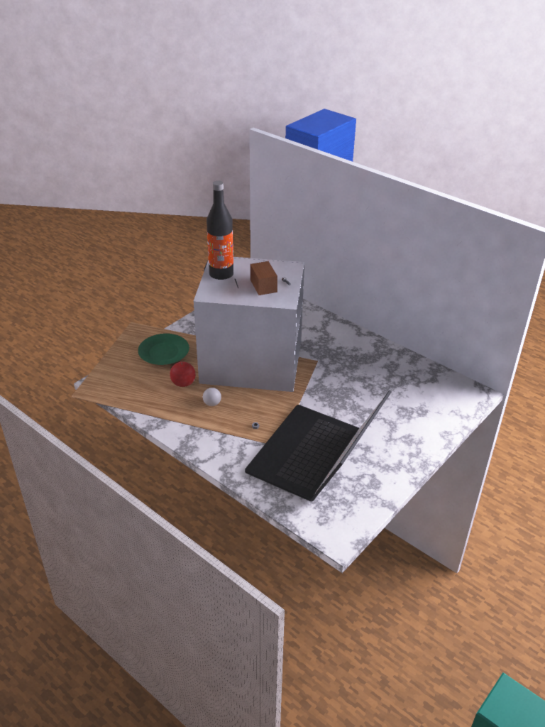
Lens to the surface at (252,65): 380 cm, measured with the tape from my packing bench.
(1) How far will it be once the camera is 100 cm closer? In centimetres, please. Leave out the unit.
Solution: 280
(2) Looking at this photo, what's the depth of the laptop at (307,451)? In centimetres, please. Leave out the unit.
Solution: 180
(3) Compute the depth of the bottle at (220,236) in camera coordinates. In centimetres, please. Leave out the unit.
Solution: 183
